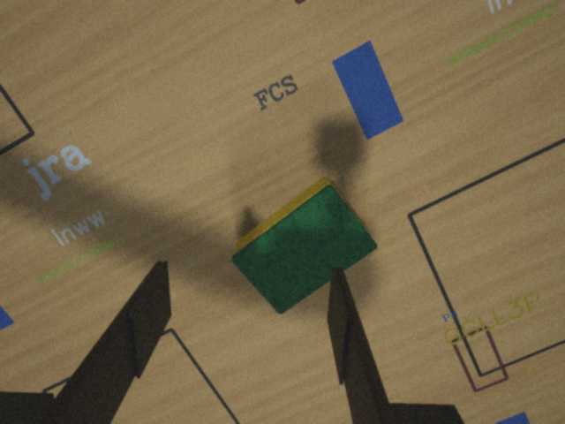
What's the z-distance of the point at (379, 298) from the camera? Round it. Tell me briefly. Its depth is about 12 in.
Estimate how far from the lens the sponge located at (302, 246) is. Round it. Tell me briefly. Close to 10 in.
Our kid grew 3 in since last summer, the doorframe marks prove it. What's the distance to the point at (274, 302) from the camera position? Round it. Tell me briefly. 10 in, roughly.
